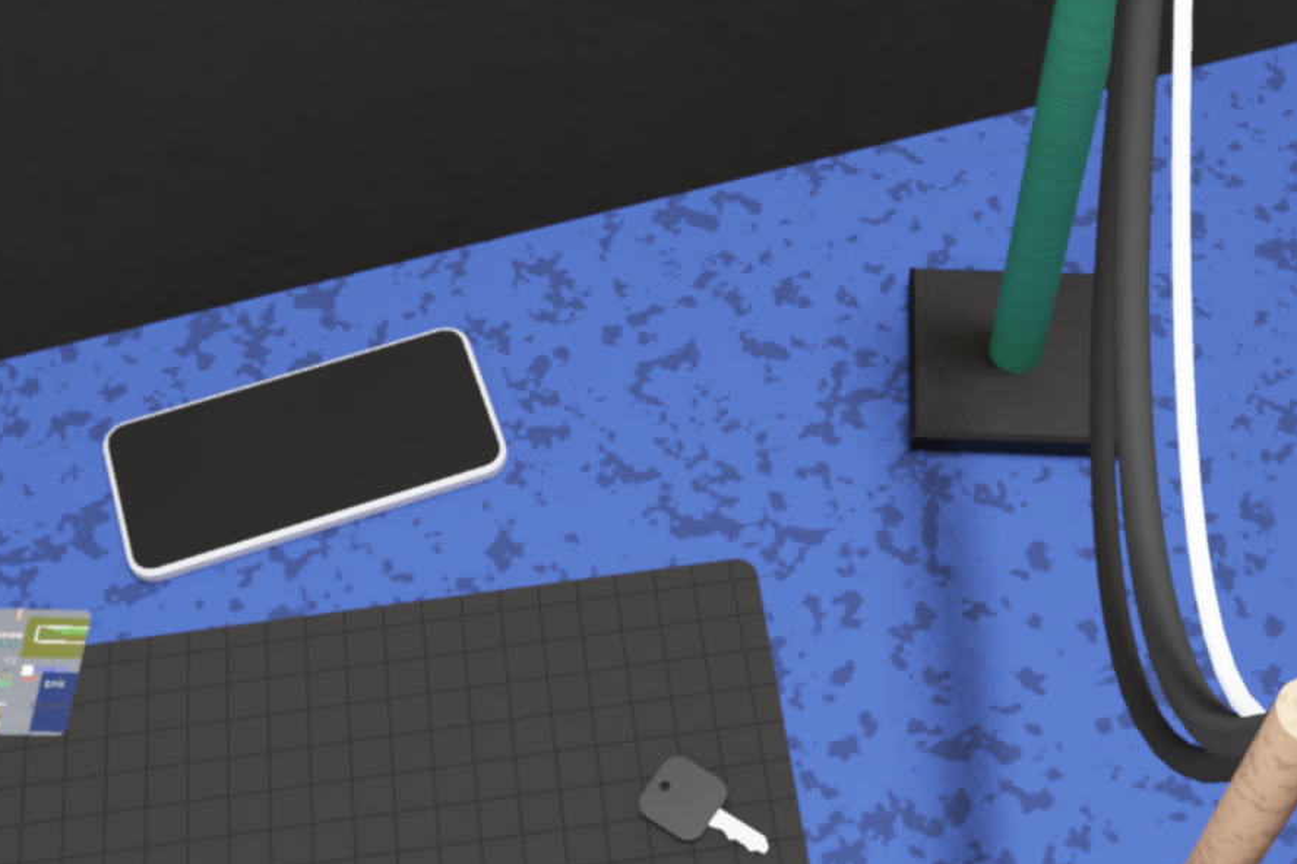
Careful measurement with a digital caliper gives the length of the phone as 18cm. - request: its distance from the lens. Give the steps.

Physical size = 18.0 cm (given)
Endpoints: (117, 508), (487, 398)
Size in the image = √((487 - 117)² + (508 - 398)²) = 386 px
Focal length ≈ 1960 px
Distance from the camera = focal length · physical size / size in the image = 1960 · 18.0 / 386 = 91.4 cm
